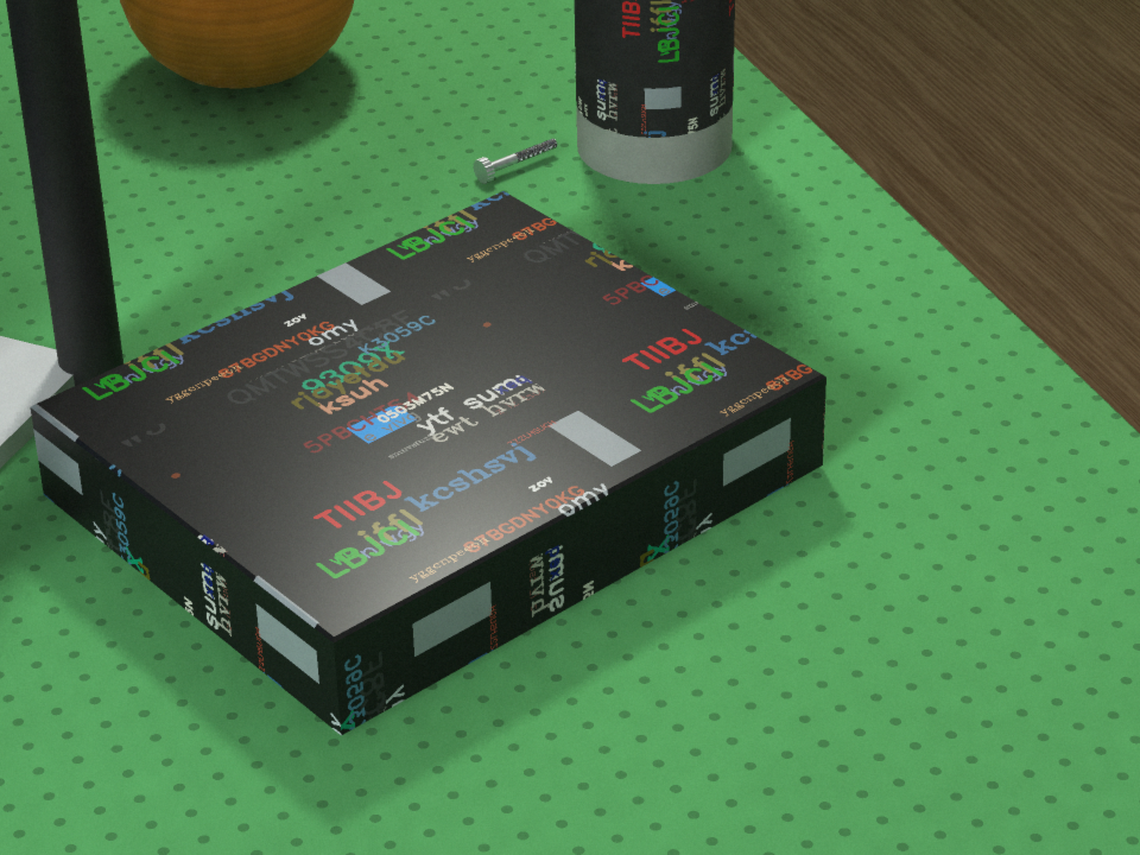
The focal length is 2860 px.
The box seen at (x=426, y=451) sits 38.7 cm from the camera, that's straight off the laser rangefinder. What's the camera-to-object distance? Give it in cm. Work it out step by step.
Depth ≈ 38.7 cm (given)
No estimate is needed, so the answer is 38.7 cm.
